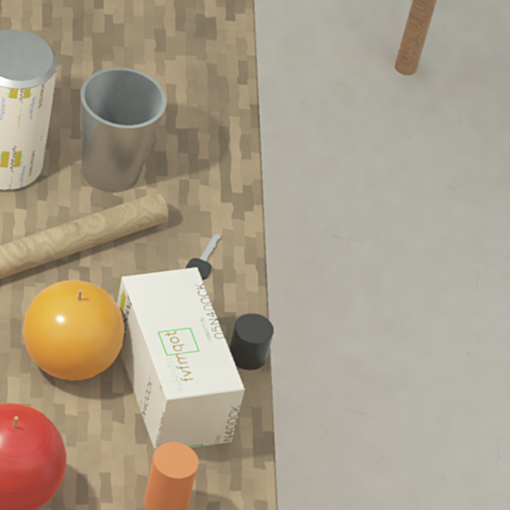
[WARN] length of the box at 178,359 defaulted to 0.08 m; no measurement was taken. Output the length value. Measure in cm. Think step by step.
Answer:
Distance from the camera ≈ 203.3 cm
Edges: (147, 273), (208, 444)
Apparent span = √((208 − 147)² + (444 − 273)²) = 182 px
Focal length ≈ 2710 px
Actual span = distance from the camera × apparent span ÷ focal length = 203.3 × 182 ÷ 2710 = 13.7 cm
